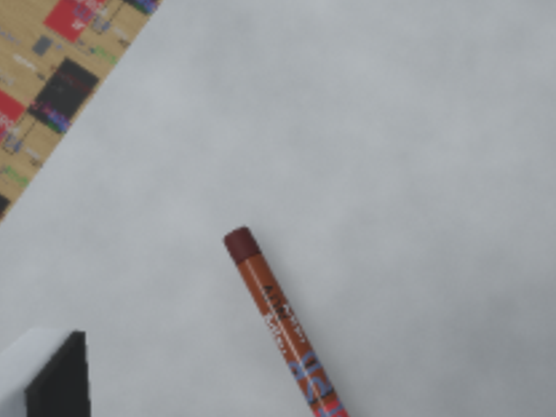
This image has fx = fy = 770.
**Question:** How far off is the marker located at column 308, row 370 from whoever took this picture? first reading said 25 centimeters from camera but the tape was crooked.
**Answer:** ~33.2 centimeters

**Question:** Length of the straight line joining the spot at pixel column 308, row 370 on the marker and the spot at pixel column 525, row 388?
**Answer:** ~9.4 centimeters

